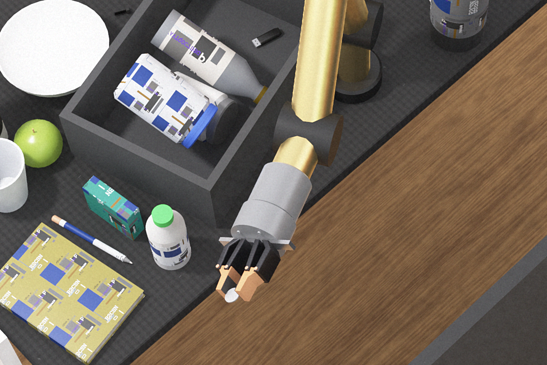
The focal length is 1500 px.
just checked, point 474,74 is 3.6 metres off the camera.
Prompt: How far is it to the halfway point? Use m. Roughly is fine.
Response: That comes to 1.8 metres.

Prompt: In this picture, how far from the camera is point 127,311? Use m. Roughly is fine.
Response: The camera is 2.5 metres from point 127,311.

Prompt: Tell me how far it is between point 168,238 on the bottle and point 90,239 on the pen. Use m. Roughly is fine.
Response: It comes to 0.2 metres.

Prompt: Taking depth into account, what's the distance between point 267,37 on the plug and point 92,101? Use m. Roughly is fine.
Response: Straight line: 0.4 metres.

